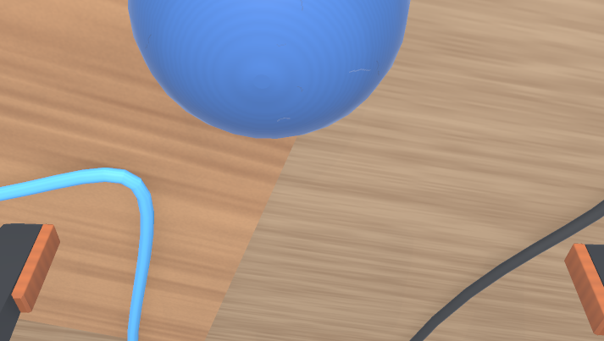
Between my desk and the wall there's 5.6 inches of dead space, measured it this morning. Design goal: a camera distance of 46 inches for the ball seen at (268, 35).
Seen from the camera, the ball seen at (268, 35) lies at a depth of 2.6 inches.
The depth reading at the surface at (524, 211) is 5.7 inches.
